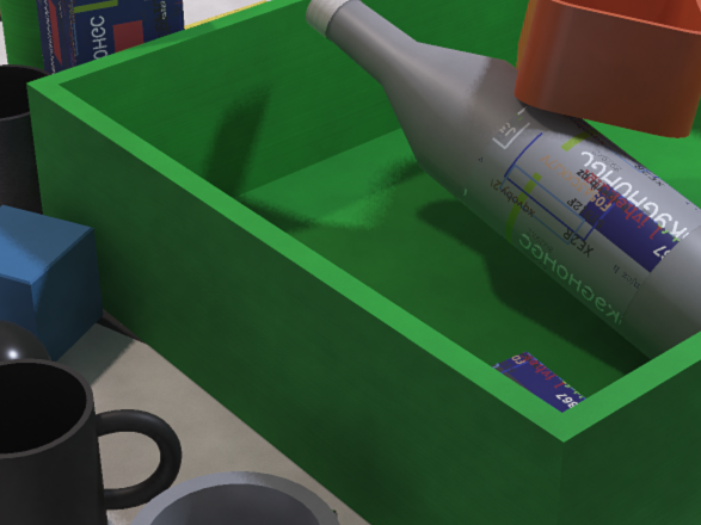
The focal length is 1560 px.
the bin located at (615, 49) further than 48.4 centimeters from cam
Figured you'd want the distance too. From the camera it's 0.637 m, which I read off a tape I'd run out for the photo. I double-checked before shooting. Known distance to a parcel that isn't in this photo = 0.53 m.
Yep.

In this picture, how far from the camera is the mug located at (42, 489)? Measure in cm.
53.6 centimeters.

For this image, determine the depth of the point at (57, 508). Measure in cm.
54.4 centimeters.

